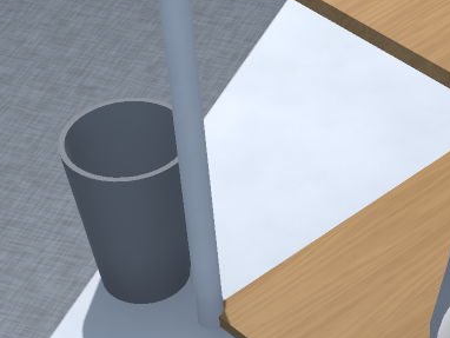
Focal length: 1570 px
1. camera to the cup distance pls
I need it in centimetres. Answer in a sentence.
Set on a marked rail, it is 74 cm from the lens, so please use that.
The camera is separated from the cup by 74 cm.
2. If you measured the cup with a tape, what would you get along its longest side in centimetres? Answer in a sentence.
The overall length of the cup works out to 10.2 cm.
